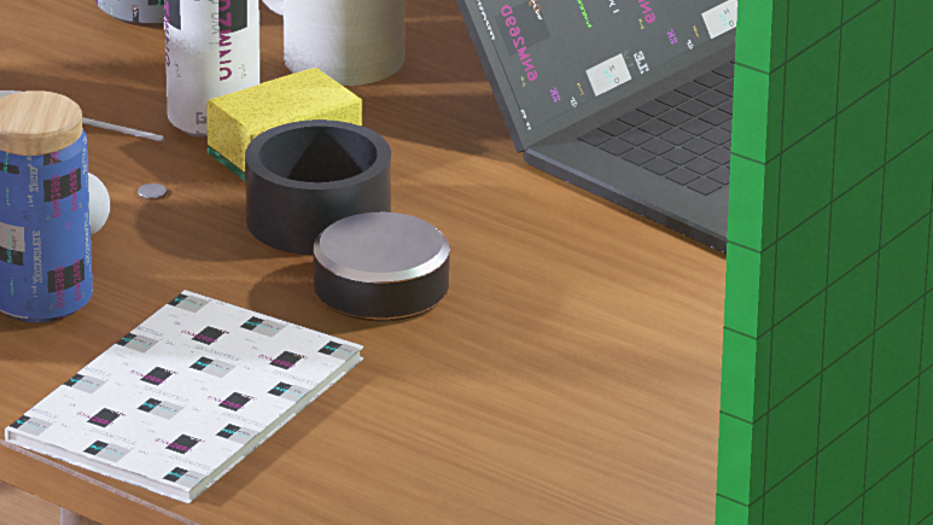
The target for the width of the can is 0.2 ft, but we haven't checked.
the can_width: 0.3 ft.
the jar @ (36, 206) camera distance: 9.5 ft.
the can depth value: 9.6 ft.
